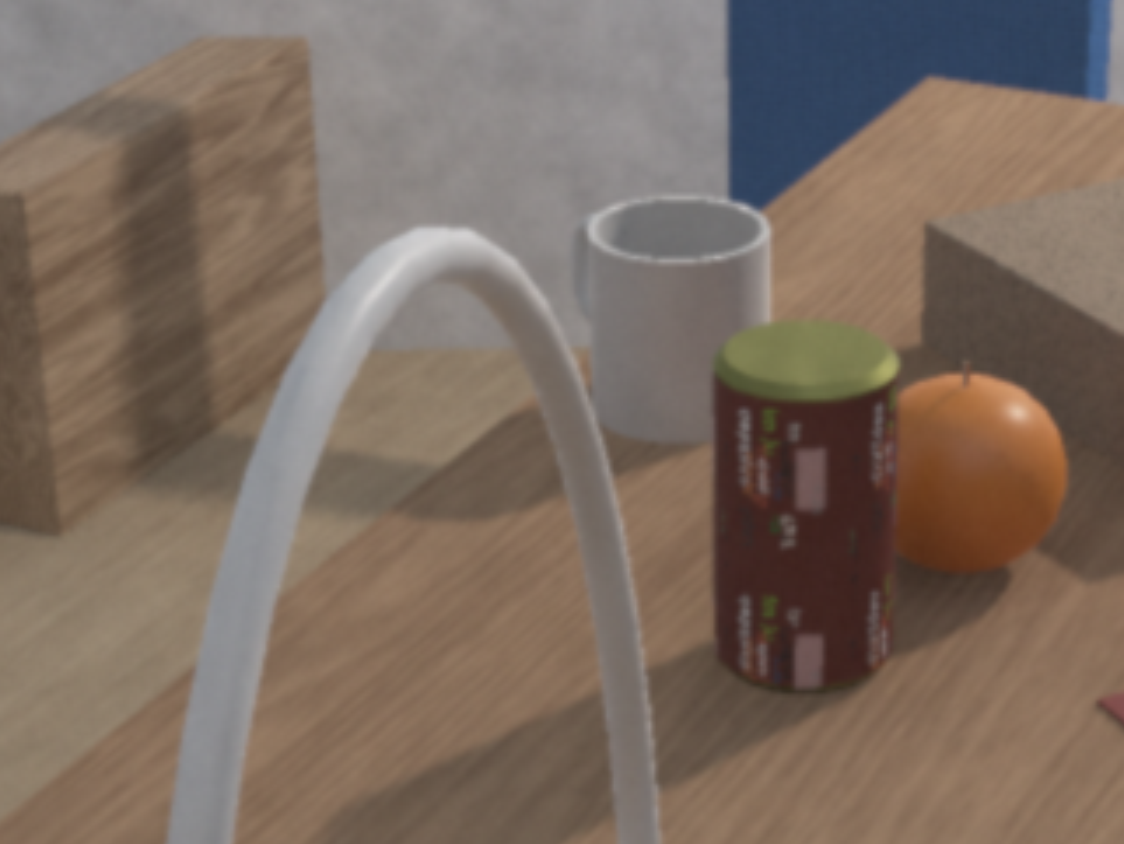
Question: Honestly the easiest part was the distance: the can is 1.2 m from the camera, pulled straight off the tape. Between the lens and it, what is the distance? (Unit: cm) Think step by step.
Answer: Distance ~ 120.0 cm, as given
No estimate is needed, so the answer is 120.0 cm.
